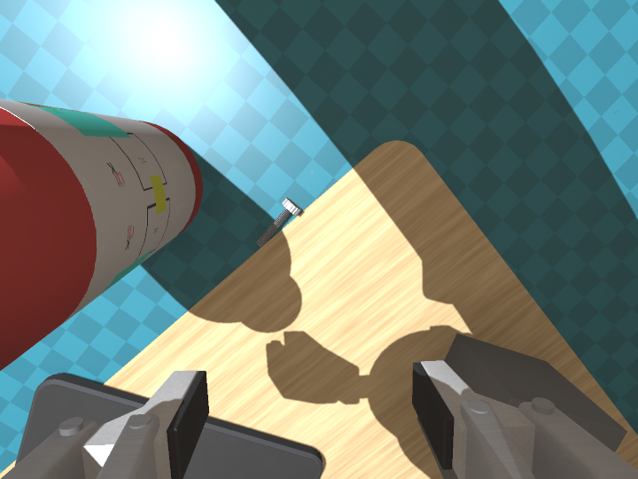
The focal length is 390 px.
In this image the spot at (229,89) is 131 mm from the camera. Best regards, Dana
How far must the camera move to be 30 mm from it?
101 mm

